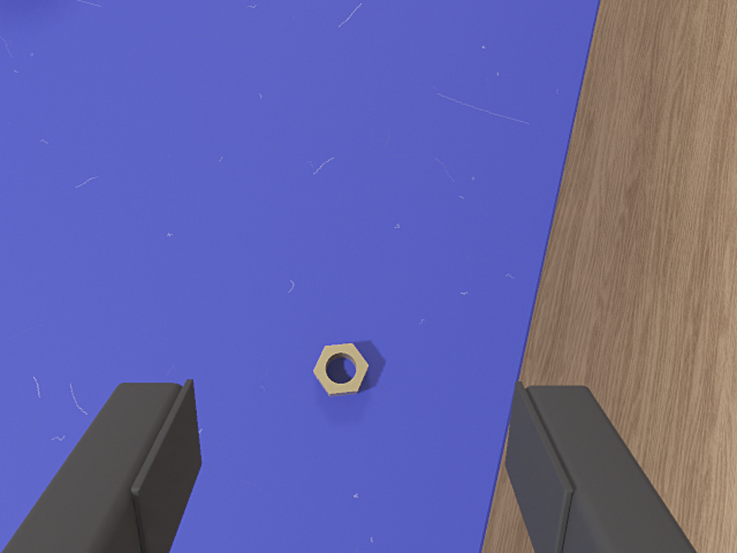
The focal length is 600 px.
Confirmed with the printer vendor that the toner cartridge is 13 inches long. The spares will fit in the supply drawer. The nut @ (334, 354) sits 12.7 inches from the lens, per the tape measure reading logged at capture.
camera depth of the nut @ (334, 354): 12.7 inches
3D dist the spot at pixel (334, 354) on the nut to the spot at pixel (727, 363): 40.3 inches
